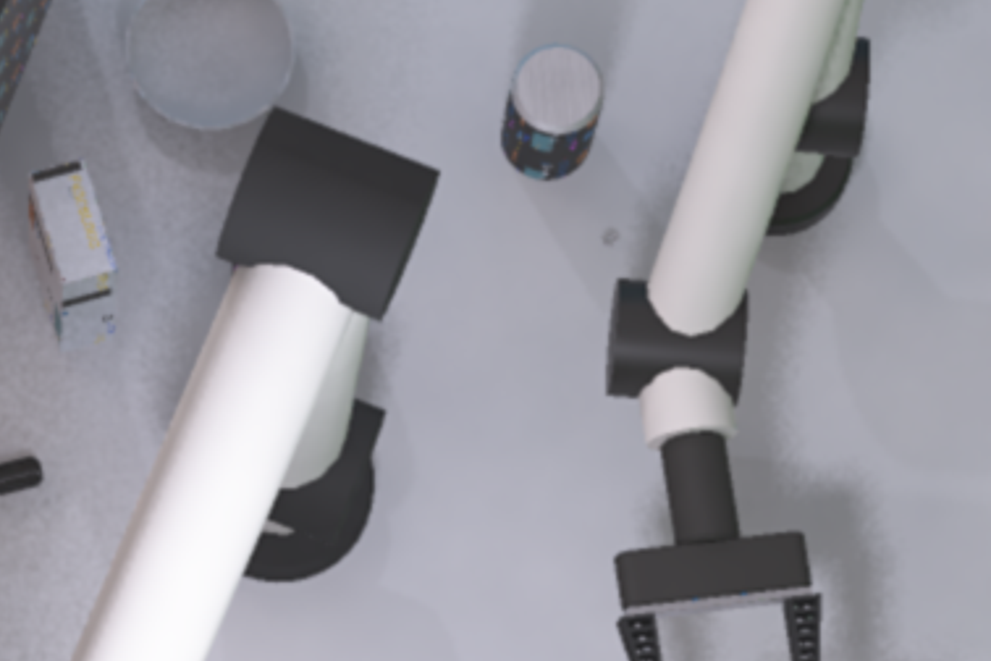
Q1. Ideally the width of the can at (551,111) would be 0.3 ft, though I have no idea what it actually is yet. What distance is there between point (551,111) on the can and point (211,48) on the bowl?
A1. Approx. 0.9 ft

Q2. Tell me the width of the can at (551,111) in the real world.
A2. Approx. 0.2 ft

